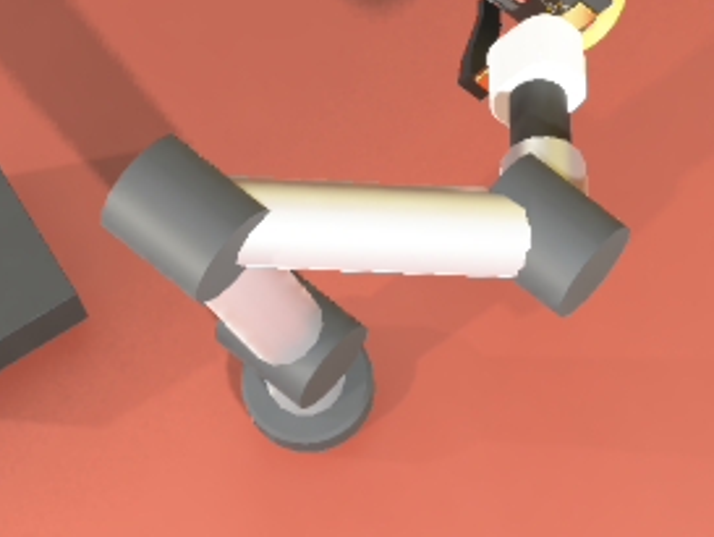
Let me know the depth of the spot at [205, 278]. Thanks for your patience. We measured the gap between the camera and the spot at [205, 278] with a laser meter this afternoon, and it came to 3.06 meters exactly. 3.06 meters
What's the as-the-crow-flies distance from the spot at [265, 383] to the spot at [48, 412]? 0.19 meters
